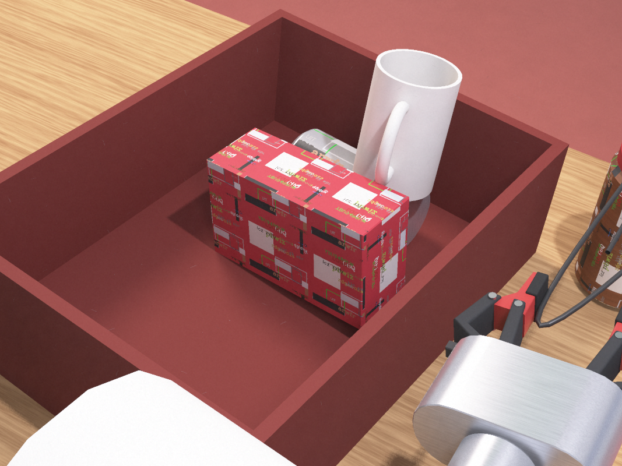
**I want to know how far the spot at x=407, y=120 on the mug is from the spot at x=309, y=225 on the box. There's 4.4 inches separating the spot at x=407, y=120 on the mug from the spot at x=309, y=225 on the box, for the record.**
4.4 inches

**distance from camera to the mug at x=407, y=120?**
about 32.2 inches

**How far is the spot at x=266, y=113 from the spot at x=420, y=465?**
about 16.4 inches

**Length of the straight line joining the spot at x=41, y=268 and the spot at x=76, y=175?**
about 3.3 inches

